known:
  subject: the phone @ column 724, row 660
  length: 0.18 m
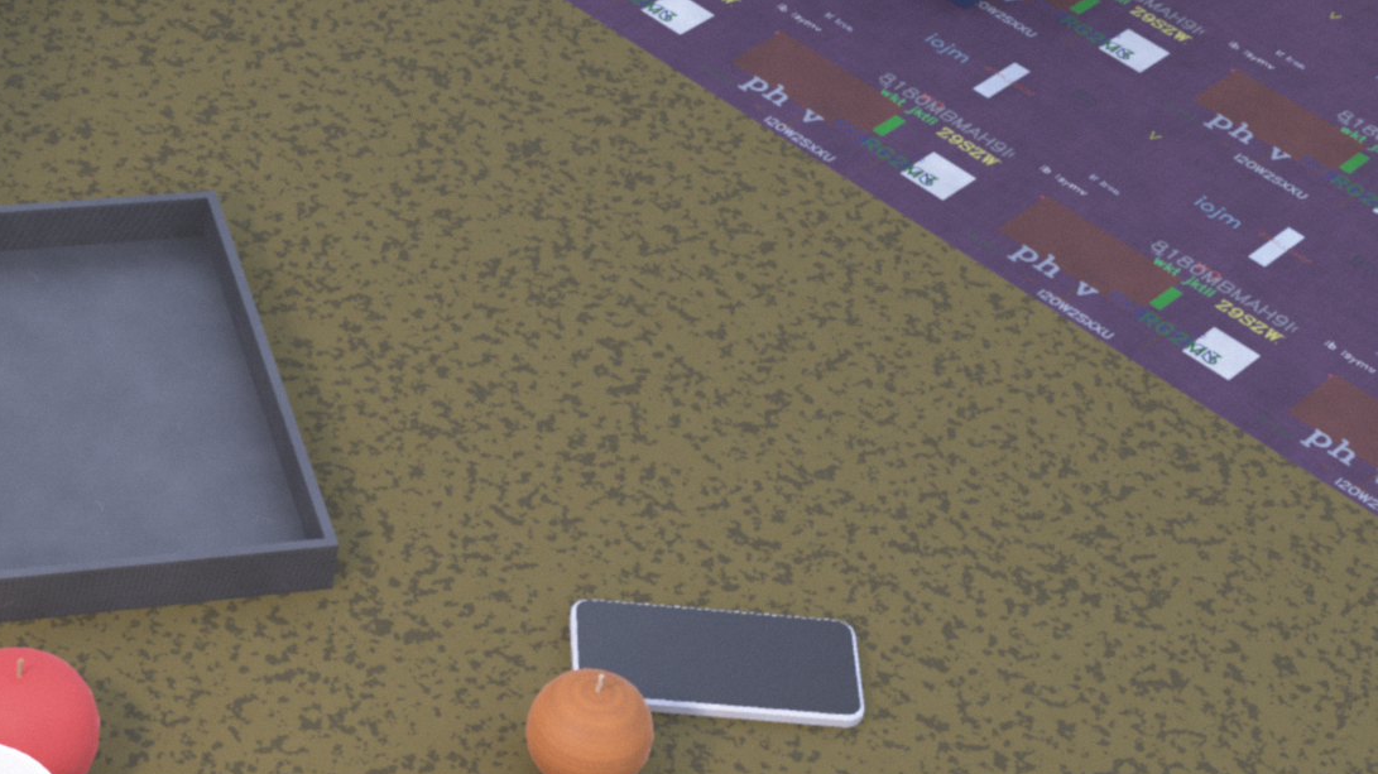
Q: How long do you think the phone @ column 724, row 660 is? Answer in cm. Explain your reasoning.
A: Real size: about 18.0 cm (as stated)
Answer: 18.0 cm
